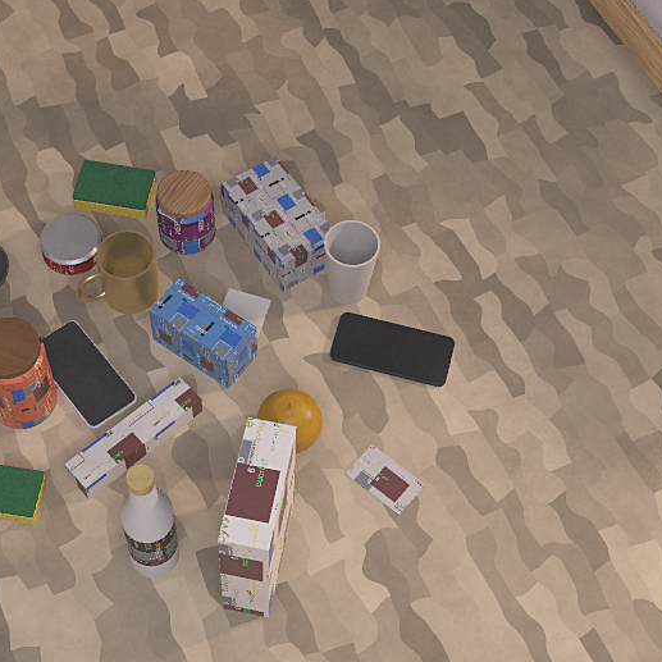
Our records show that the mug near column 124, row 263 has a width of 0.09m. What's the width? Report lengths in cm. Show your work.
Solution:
True size = 9.0 cm (as stated)
So the width is 9.0 cm.
